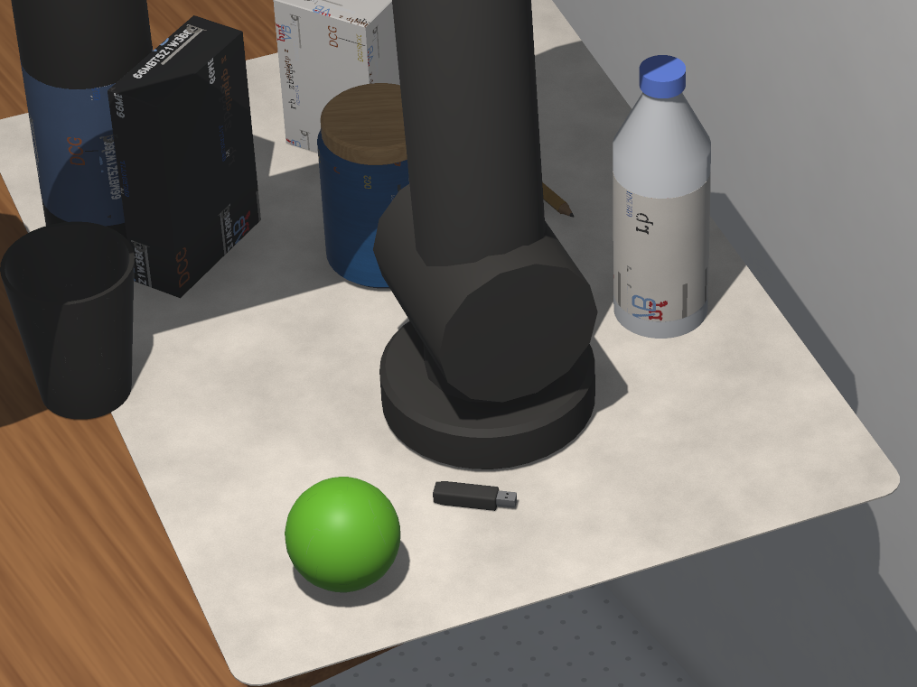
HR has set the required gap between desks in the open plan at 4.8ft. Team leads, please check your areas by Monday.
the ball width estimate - 0.2ft
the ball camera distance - 6.2ft
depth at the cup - 6.5ft
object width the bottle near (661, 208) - 0.2ft
